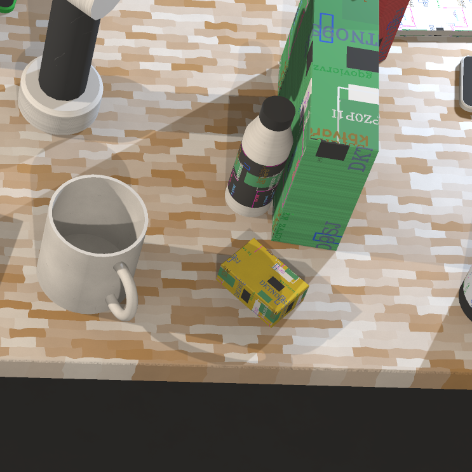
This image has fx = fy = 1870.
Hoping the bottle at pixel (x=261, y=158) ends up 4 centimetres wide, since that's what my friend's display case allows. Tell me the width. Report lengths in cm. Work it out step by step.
Depth ≈ 168.0 cm
Endpoints: (239, 148), (285, 163)
Apparent size = √((285 - 239)² + (163 - 148)²) = 48 px
Real size = depth · apparent size / focal length = 168.0 · 48 / 1870 = 4.3 cm
